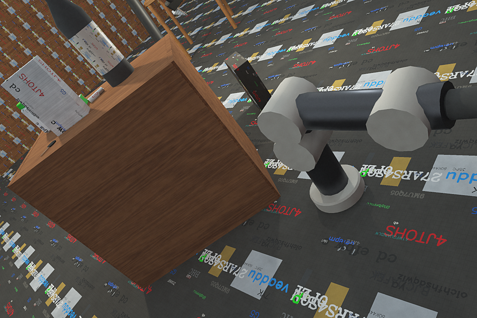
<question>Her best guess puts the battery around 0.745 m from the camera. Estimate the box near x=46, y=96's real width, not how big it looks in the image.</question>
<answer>0.108 m</answer>
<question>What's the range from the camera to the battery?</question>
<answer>0.997 m</answer>
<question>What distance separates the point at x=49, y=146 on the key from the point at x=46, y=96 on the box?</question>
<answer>0.12 m</answer>
